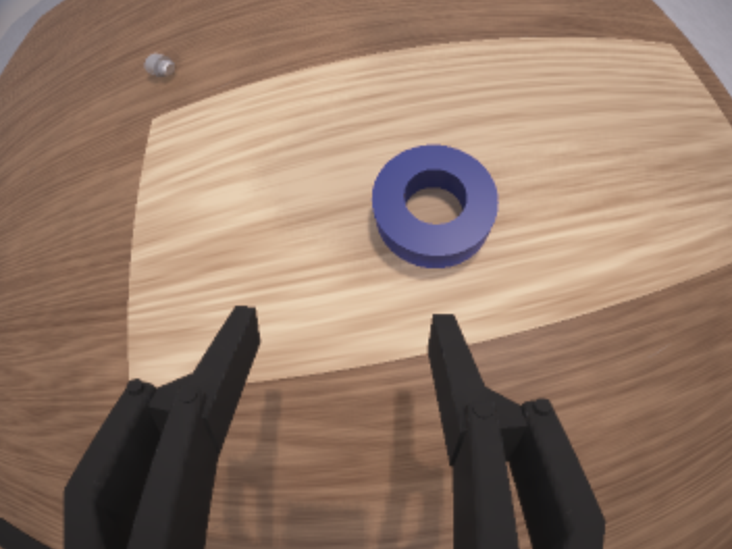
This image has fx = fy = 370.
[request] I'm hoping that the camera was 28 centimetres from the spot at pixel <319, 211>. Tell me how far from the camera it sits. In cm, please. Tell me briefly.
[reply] 20.7 centimetres from the camera.
